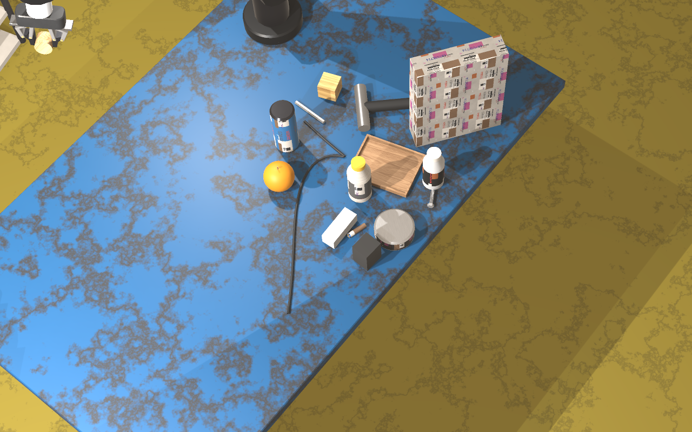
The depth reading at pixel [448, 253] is 3.49 metres.
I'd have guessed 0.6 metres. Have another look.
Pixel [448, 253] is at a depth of 3.49 metres.
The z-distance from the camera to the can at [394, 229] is 2.58 metres.
